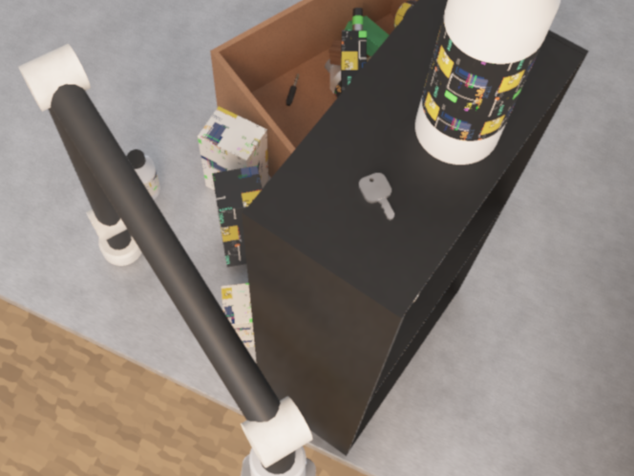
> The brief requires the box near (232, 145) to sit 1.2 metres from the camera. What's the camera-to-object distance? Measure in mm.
1303
